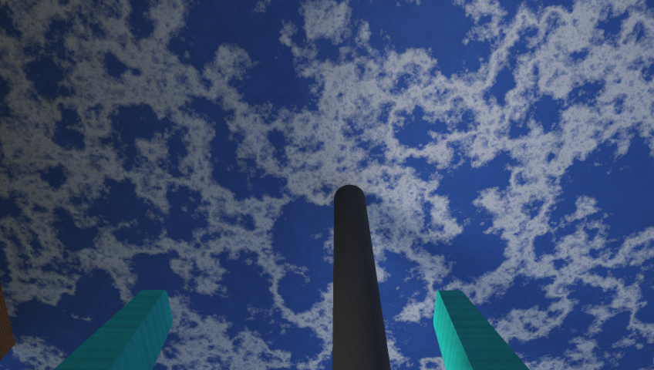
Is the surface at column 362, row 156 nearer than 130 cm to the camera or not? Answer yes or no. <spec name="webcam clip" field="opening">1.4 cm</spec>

Yes.

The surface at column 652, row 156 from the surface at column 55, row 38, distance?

158.5 cm.

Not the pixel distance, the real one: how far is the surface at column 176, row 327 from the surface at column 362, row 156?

88.4 cm.

